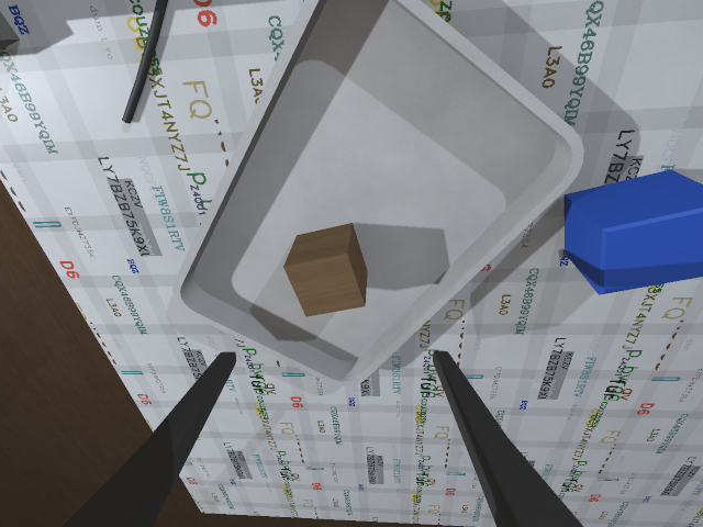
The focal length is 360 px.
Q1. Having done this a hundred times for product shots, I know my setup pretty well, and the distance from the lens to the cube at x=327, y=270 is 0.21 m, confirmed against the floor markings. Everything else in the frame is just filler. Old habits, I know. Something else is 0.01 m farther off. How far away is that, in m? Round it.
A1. 0.22

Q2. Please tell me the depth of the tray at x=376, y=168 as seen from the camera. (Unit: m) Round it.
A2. 0.22

